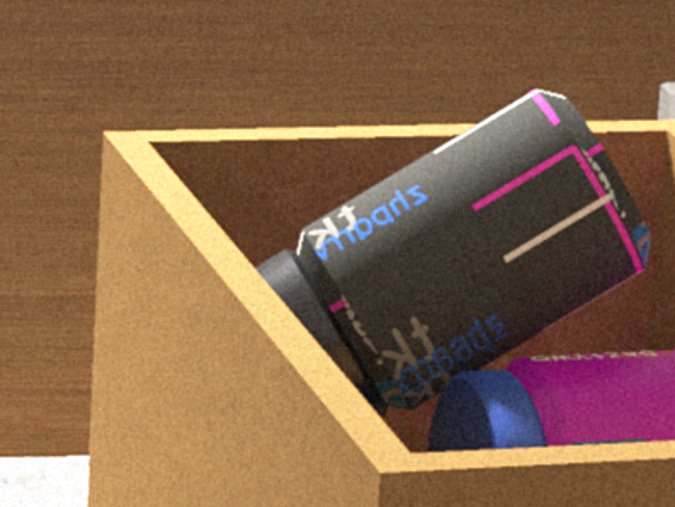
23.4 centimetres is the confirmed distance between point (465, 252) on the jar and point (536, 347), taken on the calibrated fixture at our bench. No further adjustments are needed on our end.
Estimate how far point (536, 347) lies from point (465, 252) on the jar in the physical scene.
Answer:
23.4 centimetres
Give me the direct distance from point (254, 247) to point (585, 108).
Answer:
442.7 centimetres
